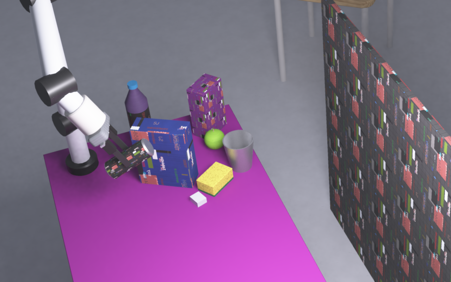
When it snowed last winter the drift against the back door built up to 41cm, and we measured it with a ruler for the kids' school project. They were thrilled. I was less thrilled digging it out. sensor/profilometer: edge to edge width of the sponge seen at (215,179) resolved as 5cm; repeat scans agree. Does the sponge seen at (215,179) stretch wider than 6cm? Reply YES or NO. NO
